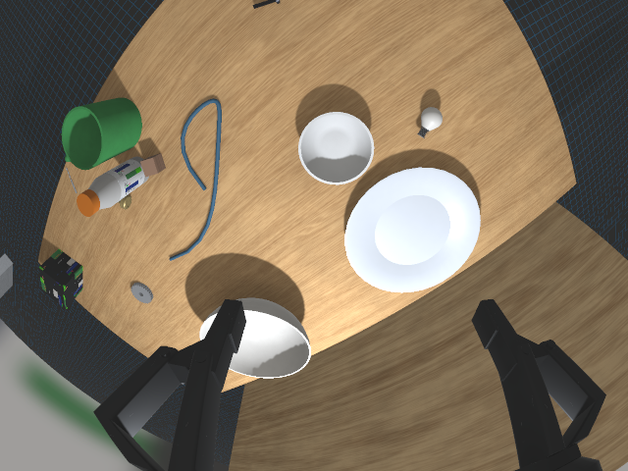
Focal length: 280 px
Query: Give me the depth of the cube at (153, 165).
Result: 0.333 m
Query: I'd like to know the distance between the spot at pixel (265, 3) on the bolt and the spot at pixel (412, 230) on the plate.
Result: 0.361 m
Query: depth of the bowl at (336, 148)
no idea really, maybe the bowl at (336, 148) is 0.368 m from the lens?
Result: 0.34 m
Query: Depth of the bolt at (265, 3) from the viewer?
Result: 0.245 m
